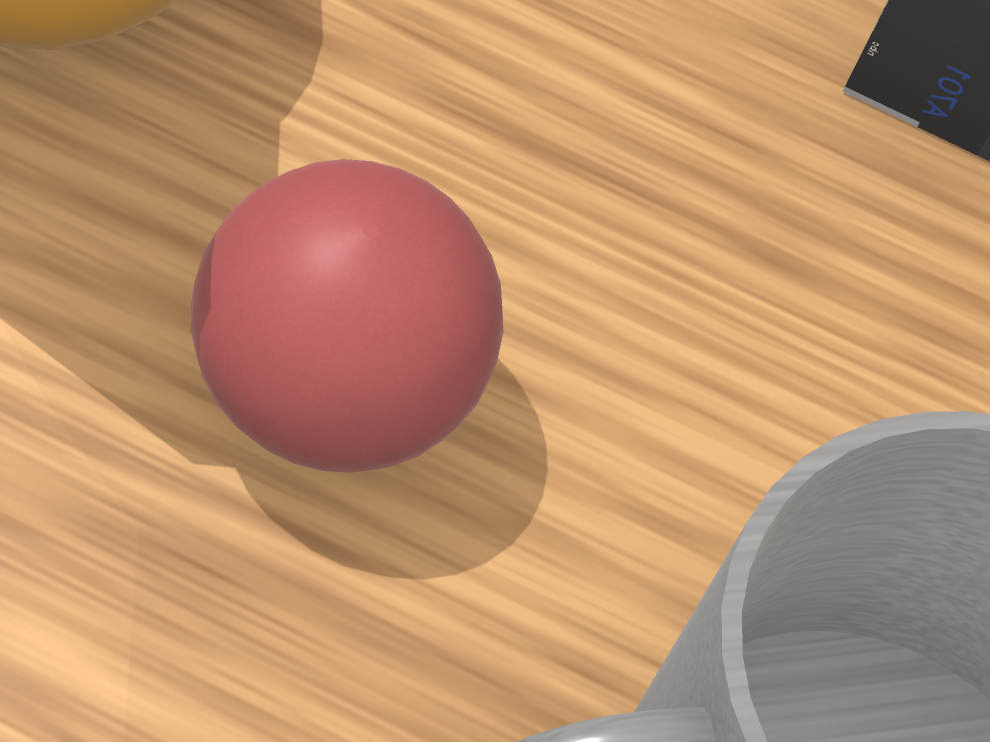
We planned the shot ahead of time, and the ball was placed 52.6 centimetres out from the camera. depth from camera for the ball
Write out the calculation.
Distance from the camera ≈ 52.6 cm (given)
So the depth is 52.6 cm.
